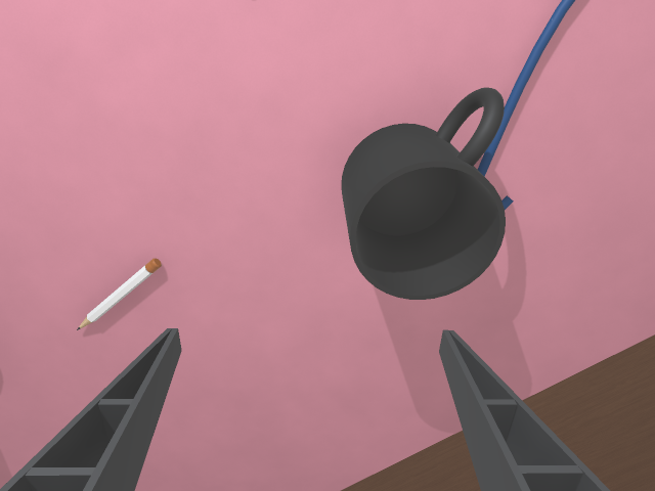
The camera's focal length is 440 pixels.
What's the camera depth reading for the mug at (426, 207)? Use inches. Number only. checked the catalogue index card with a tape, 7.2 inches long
12.1
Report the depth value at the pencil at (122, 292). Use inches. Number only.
12.9
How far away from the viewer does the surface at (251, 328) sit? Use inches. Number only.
14.1
